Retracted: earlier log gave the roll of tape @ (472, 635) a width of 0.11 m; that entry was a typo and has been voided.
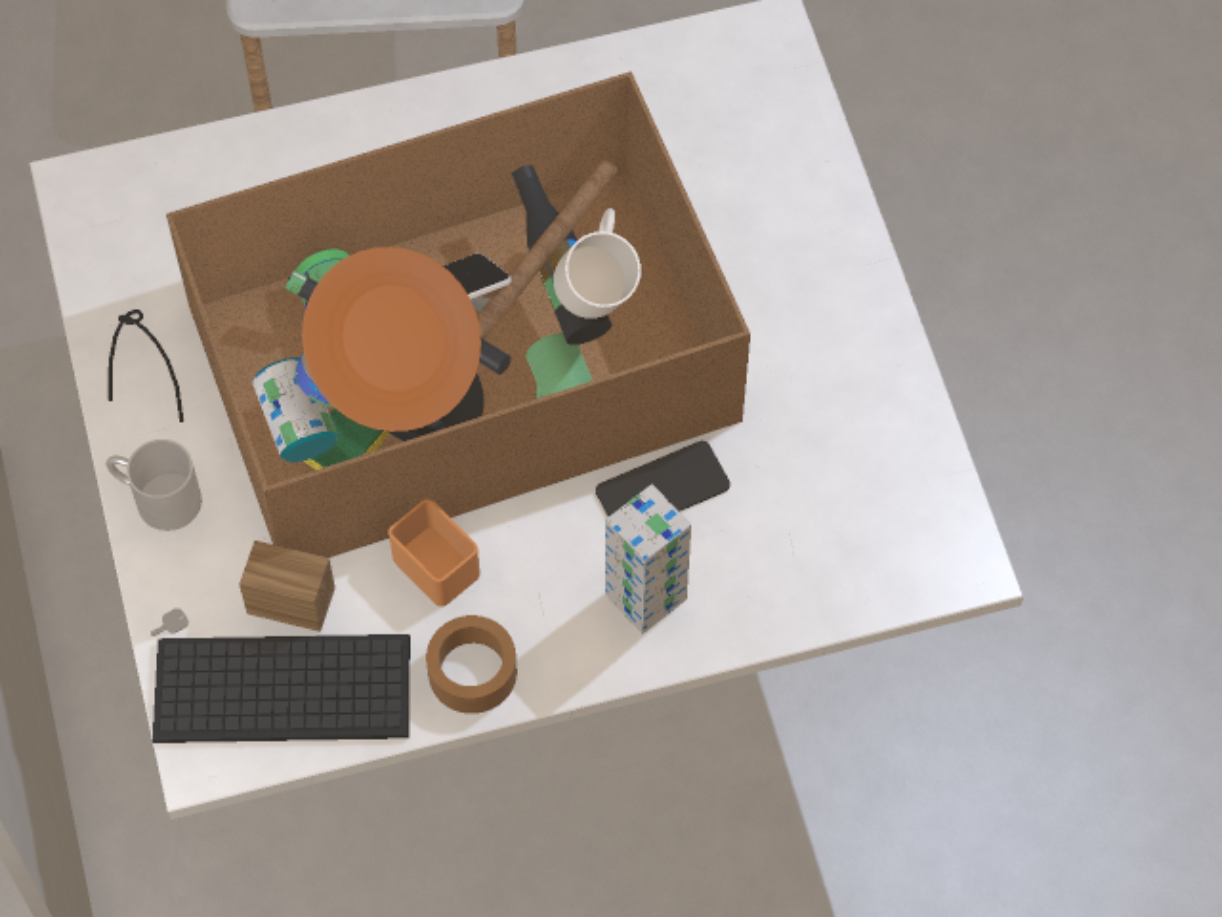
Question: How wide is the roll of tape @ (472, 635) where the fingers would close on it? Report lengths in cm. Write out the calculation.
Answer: Distance from the camera ≈ 337.5 cm
Endpoints: (429, 669), (514, 659)
Size in pixels = √((514 - 429)² + (669 - 659)²) = 86 px
Focal length ≈ 2870 px
Real size = distance from the camera × size in pixels / focal length = 337.5 × 86 / 2870 = 10.1 cm
